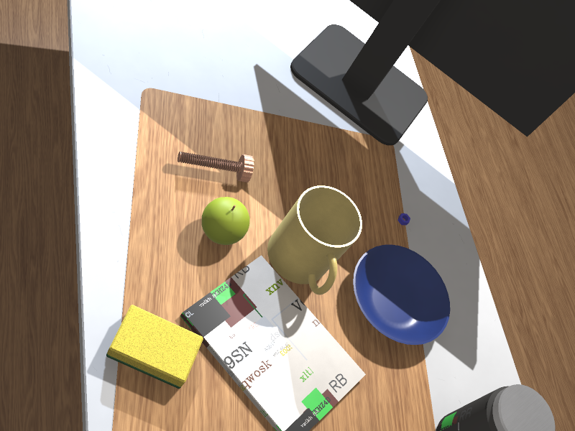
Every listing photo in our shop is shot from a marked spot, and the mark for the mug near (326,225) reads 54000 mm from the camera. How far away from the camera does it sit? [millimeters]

It looks closer to 986 mm, so I'd double-check that 54000 mm.

